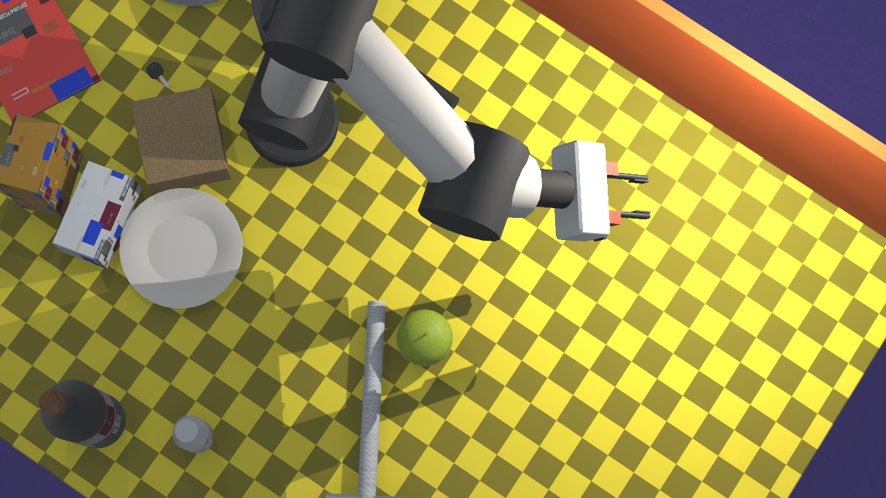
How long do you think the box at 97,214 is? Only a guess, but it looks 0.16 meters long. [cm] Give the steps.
Distance ≈ 203.8 cm
Edges: (79, 257), (116, 171)
Apparent size = √((116 − 79)² + (257 − 171)²) = 94 px
Focal length ≈ 1490 px
True size = distance × apparent size ÷ focal length = 203.8 × 94 ÷ 1490 = 12.9 cm
